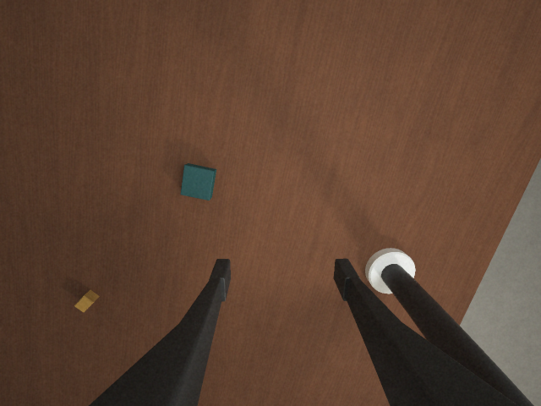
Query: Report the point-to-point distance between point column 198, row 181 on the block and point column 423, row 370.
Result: I'd say 39.3 centimetres.
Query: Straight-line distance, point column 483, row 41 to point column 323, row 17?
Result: Around 25.7 centimetres, point to point.
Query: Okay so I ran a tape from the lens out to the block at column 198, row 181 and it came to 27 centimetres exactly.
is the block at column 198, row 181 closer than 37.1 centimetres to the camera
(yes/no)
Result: yes
